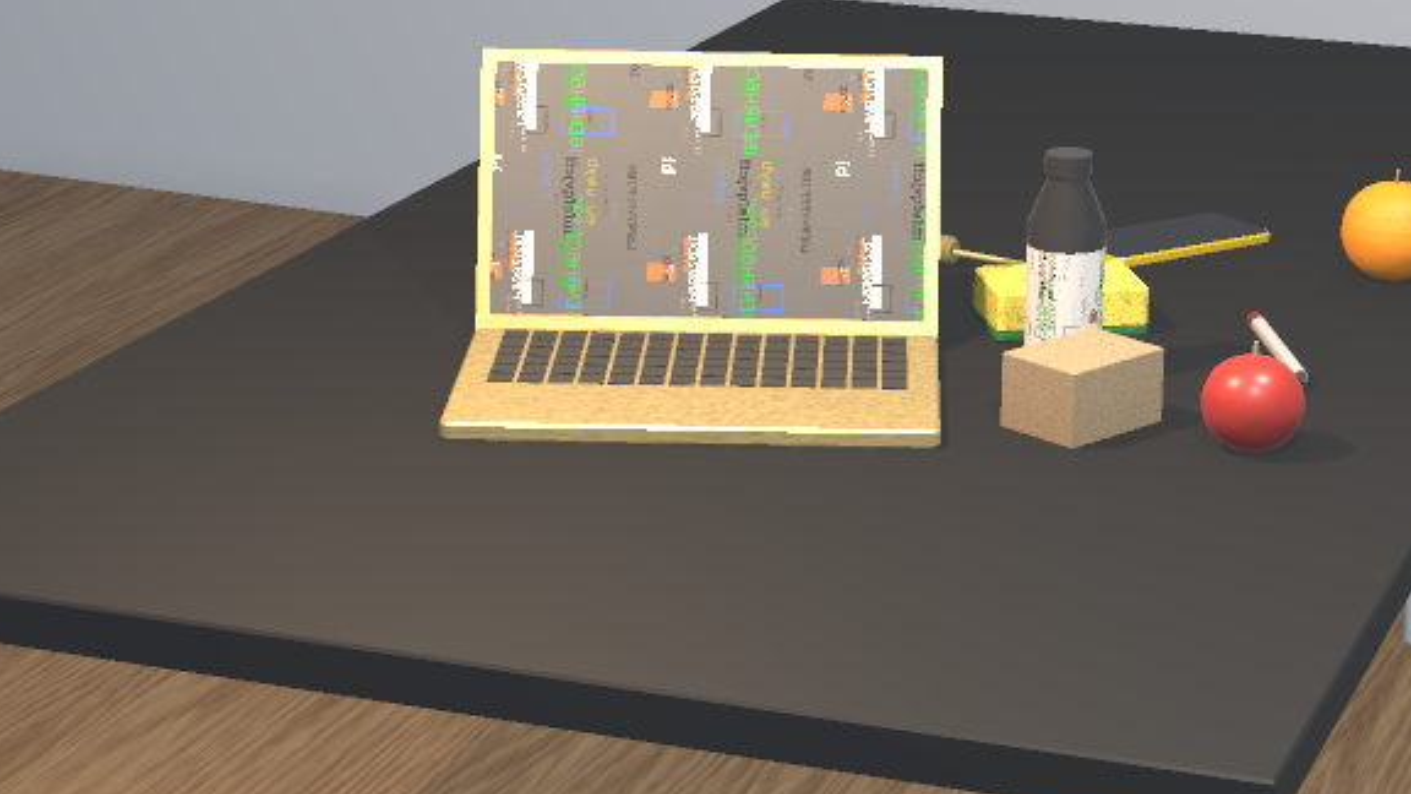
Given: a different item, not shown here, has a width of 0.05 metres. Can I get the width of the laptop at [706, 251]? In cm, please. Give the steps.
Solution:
Depth ≈ 235.9 cm
Edges: (479, 244), (937, 252)
Apparent span = √((937 − 479)² + (252 − 244)²) = 458 px
Focal length ≈ 3590 px
True span = depth × apparent span / focal length = 235.9 × 458 / 3590 = 30.1 cm
